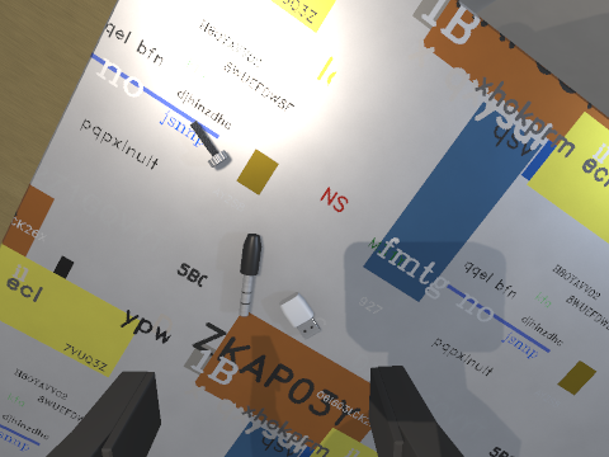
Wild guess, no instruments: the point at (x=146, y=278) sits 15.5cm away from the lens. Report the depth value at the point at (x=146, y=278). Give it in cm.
It's 24.7cm away.
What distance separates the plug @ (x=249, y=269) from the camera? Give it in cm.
23.4cm.
